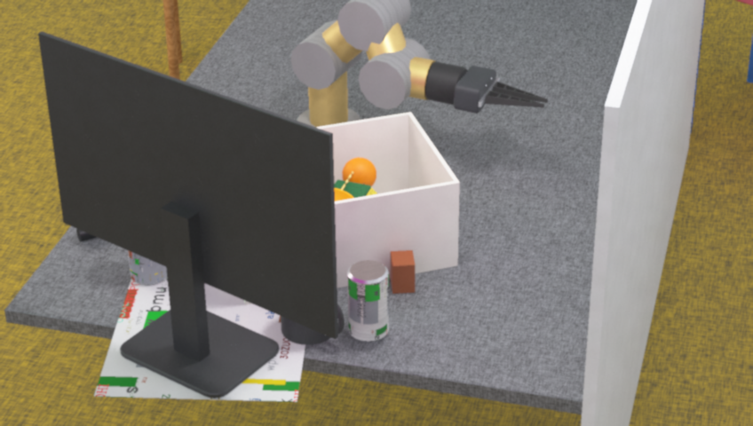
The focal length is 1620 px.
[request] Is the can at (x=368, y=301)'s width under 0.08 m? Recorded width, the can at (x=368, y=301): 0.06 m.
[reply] yes
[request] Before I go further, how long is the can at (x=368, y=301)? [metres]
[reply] approx. 0.12 m
